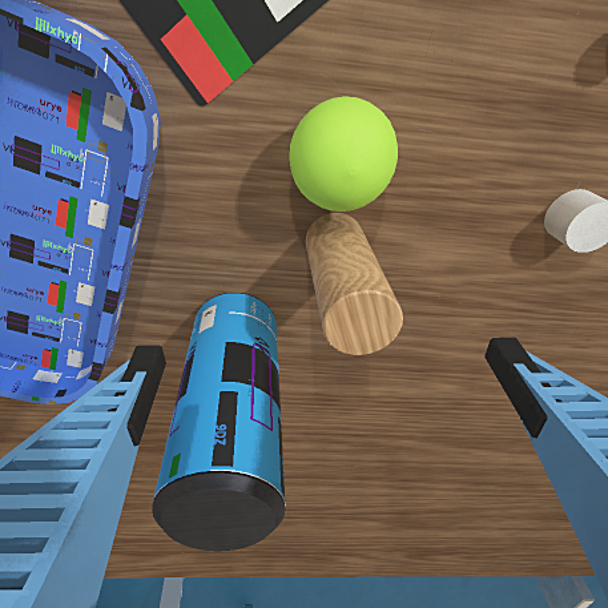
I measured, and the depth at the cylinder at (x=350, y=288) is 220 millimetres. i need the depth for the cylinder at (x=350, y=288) The cylinder at (x=350, y=288) has a depth from the camera of 220 millimetres.
